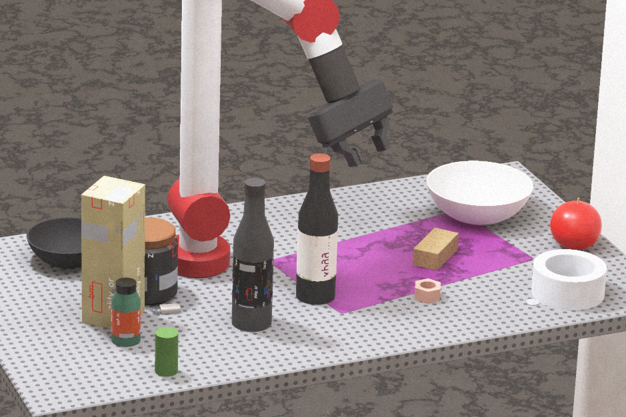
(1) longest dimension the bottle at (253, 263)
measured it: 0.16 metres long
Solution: 0.16 metres
